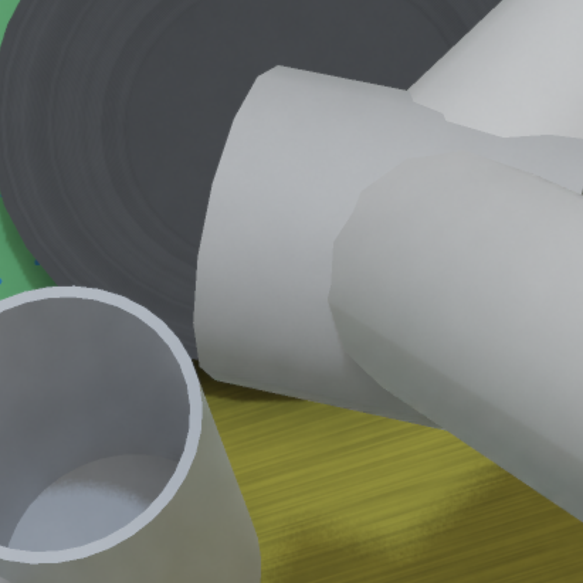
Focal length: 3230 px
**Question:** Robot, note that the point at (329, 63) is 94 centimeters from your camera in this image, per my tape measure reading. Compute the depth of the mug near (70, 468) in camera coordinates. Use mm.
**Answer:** 893

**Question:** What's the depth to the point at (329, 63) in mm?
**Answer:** 940

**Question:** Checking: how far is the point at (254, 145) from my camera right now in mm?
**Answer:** 660

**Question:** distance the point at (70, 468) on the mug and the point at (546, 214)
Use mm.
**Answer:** 330

